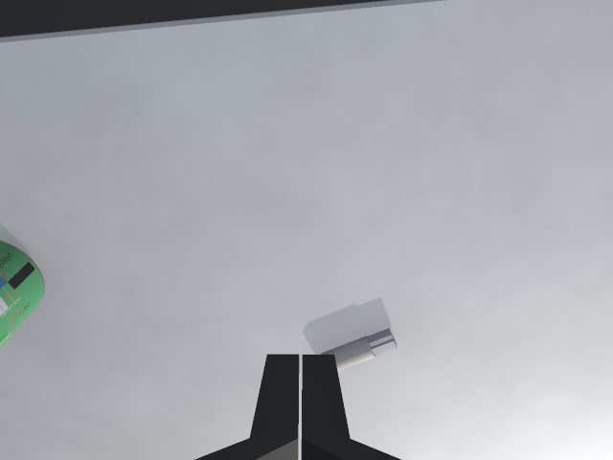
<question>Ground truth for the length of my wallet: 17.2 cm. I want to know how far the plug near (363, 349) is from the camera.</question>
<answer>28.1 cm</answer>
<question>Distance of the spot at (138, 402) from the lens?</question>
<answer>31.5 cm</answer>
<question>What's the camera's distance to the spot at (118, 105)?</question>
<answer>22.5 cm</answer>
